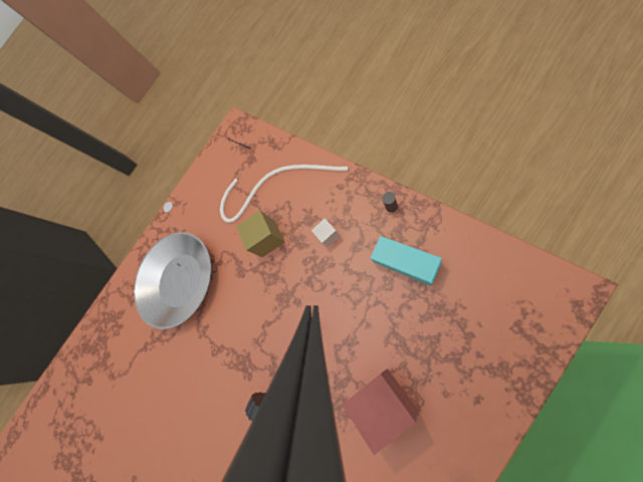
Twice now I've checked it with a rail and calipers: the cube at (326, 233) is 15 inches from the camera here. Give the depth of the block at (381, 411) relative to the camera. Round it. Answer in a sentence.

The camera is separated from the block at (381, 411) by 11 inches.

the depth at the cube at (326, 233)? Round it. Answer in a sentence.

The z-distance from the camera to the cube at (326, 233) is 15 inches.

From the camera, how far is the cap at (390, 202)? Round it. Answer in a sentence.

In camera coordinates, the cap at (390, 202) has a depth of 14 inches.

